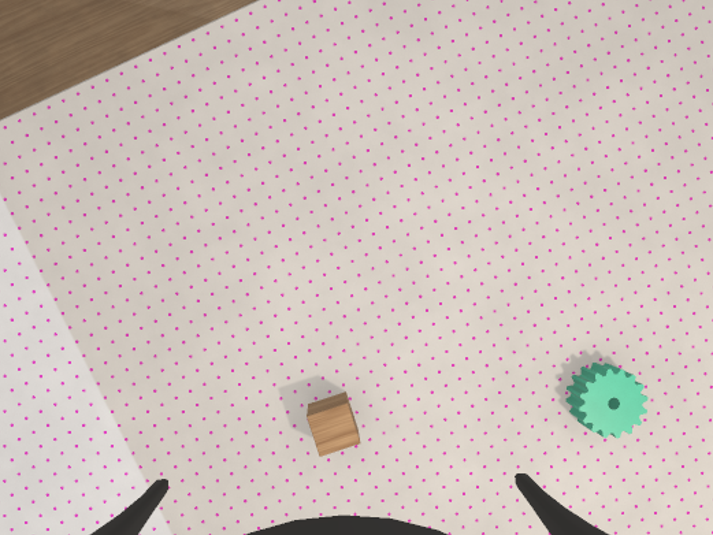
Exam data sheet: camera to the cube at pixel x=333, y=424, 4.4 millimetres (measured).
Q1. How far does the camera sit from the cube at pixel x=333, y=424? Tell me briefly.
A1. I think there's been a mix-up: it looks like 375 millimetres, not 4.4 millimetres.

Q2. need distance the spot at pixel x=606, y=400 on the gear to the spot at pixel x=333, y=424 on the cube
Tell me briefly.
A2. That's roughly 211 millimetres.

